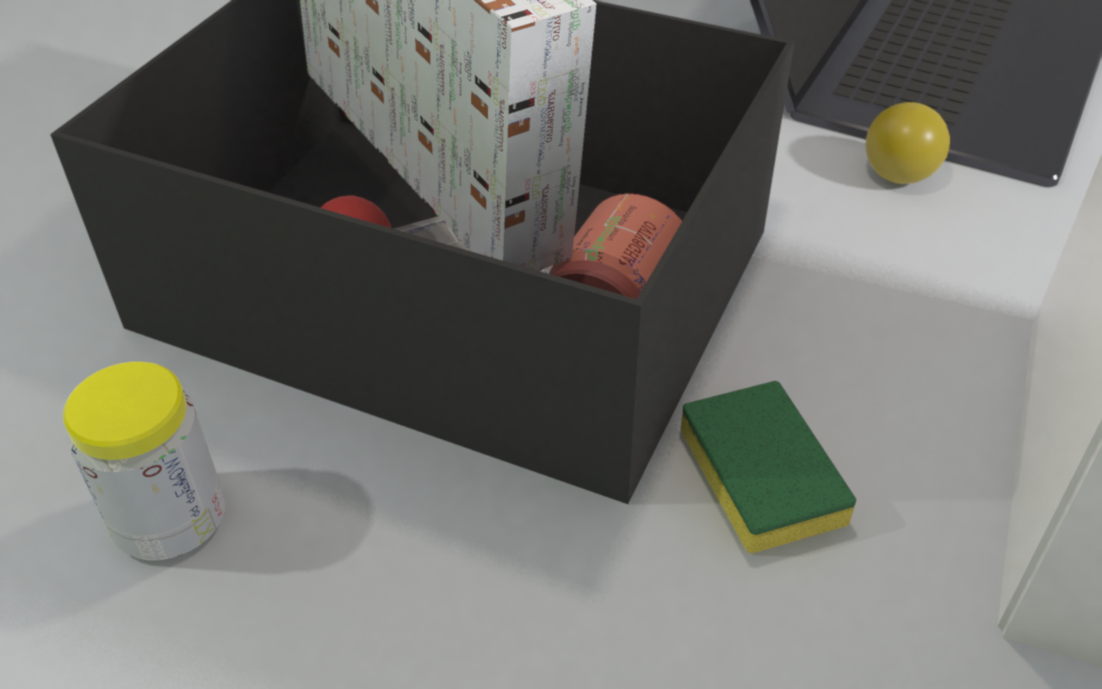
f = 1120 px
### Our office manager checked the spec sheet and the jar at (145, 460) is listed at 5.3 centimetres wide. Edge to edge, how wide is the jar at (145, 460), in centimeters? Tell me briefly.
5.3 centimetres wide.

